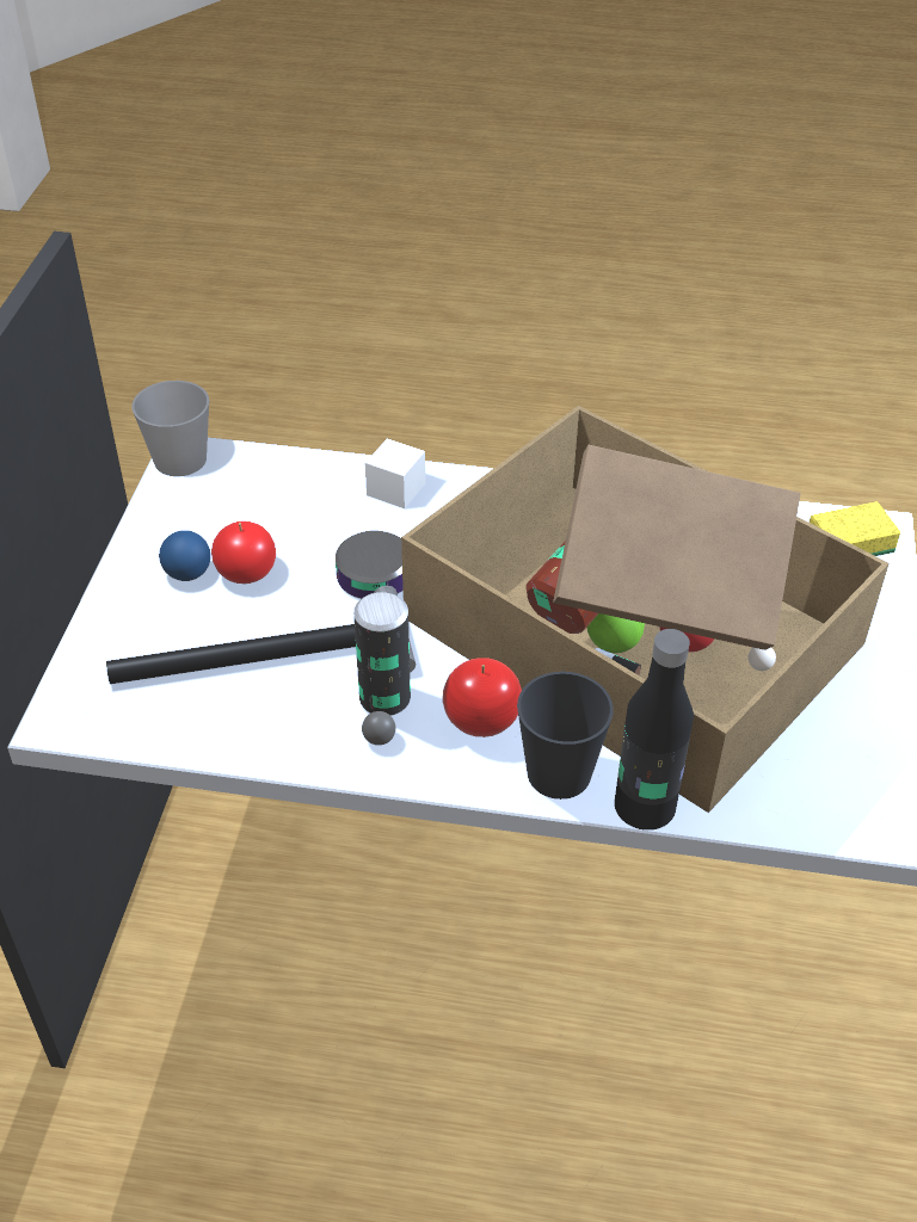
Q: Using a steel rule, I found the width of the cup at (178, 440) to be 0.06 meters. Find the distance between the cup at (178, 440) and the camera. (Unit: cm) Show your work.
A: Real size = 6.0 cm (given)
Opposite edges: (140, 428), (207, 428)
Size in pixels = 207 - 140 = 67 px
Focal length ≈ 1420 px
Depth = focal length × real size / size in pixels = 1420 × 6.0 / 67 = 127.2 cm
